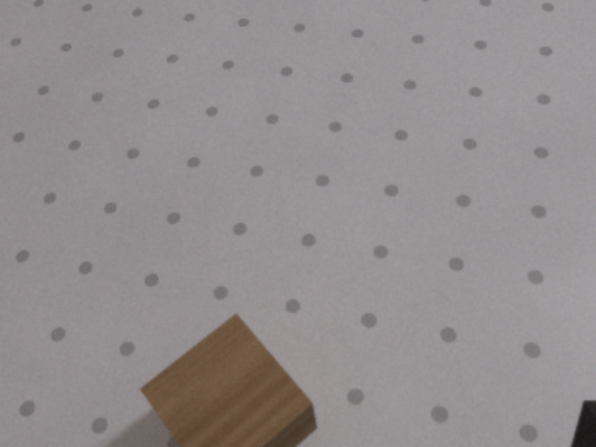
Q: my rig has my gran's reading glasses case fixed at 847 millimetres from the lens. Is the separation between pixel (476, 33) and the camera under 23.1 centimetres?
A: Yes
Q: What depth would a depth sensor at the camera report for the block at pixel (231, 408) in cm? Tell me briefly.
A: Around 10.8 centimetres.
